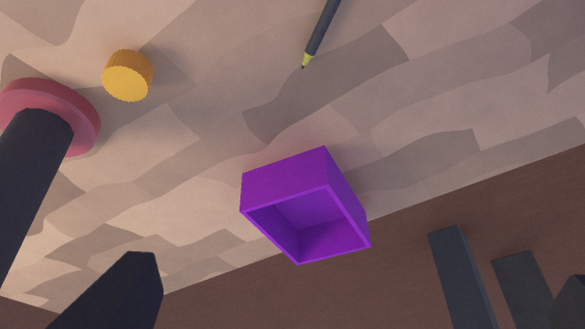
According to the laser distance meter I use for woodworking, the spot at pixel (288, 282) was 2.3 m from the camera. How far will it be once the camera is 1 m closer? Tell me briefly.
Going by the figure you gave, it's 1.3 m.

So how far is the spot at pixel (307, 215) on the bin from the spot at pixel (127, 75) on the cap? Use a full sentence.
A string stretched from the spot at pixel (307, 215) on the bin to the spot at pixel (127, 75) on the cap would measure 0.25 m.

